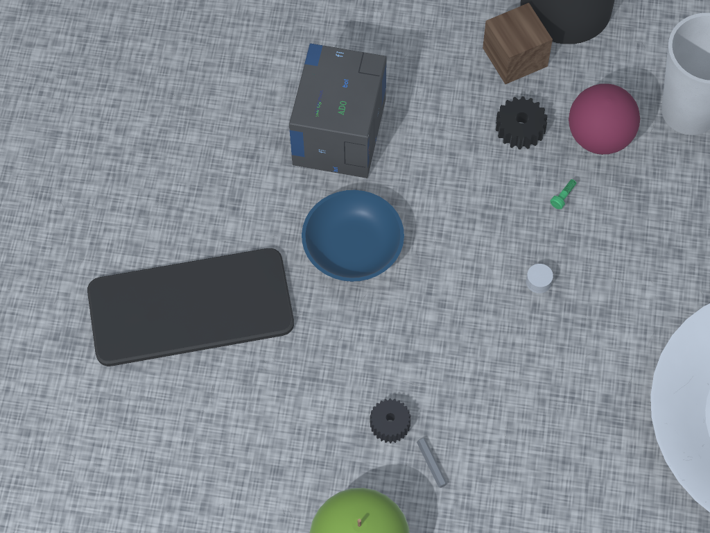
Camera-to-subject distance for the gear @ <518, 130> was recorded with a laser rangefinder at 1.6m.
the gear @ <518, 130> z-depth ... 1.6m.
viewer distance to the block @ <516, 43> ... 1.6m.
